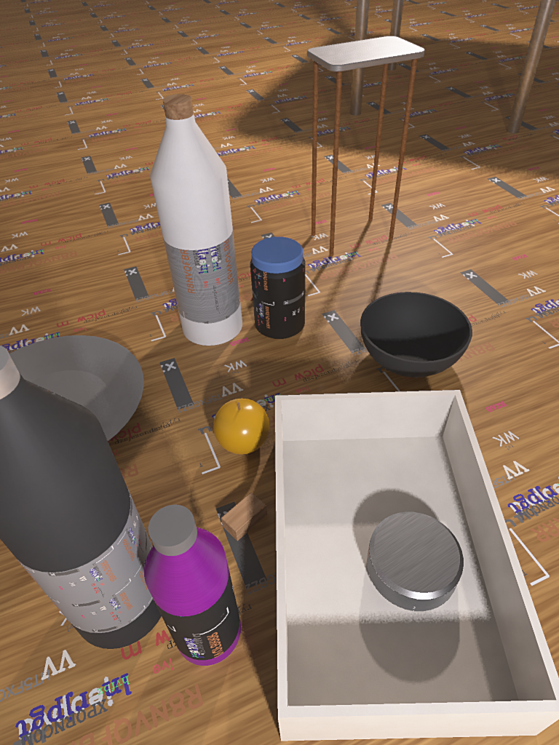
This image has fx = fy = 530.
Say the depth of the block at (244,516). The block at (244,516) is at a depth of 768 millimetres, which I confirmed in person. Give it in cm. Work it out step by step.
Depth = 76.8 cm (from the question)
No estimate is needed, so the answer is 76.8 cm.
